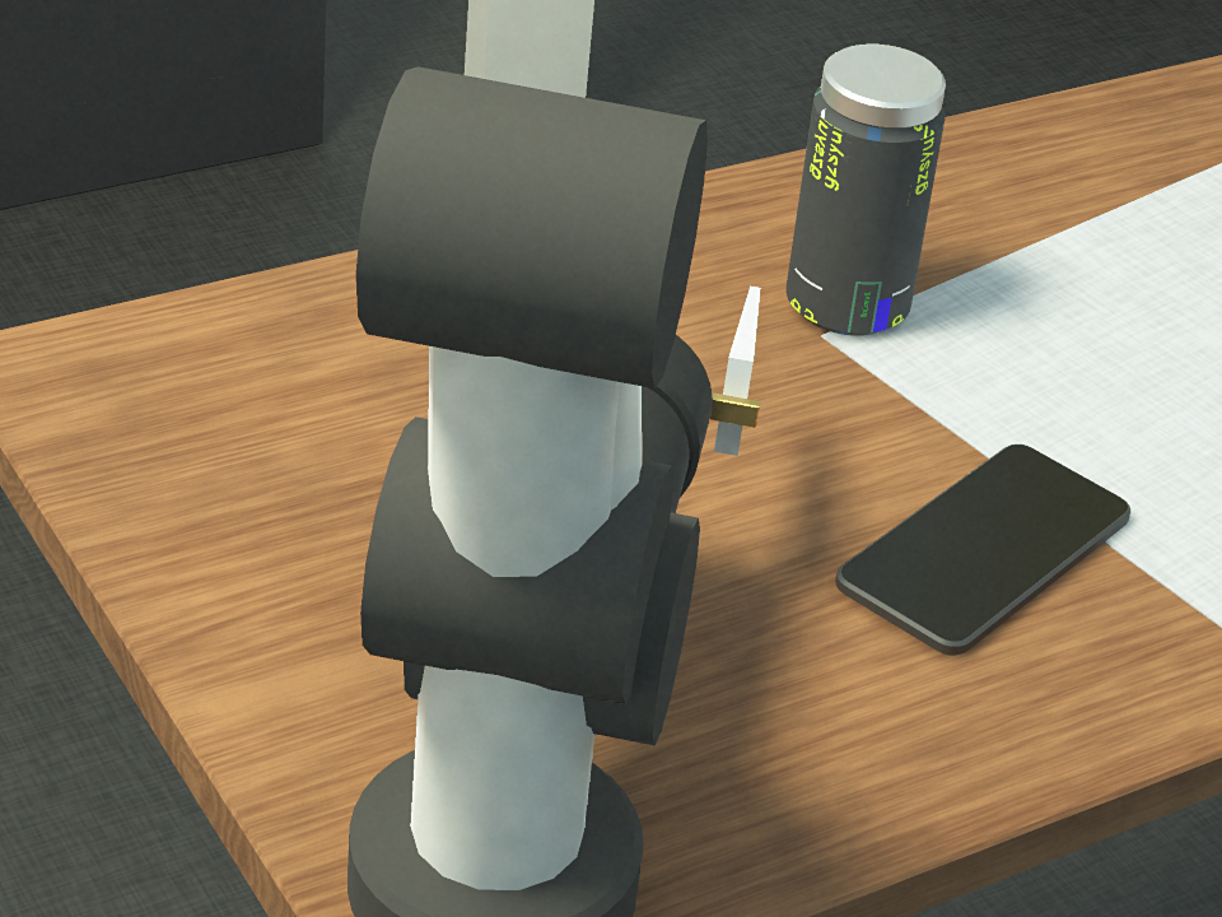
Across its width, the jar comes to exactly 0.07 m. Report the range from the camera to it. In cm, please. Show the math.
True size ≈ 7.0 cm (from the question)
Opposite edges: (802, 179), (929, 200)
Size in pixels = sqrt((929 - 802)^2 + (200 - 179)^2) = 129 px
Focal length ≈ 2840 px
Depth = focal length * true size / size in pixels = 2840 * 7.0 / 129 = 154.1 cm
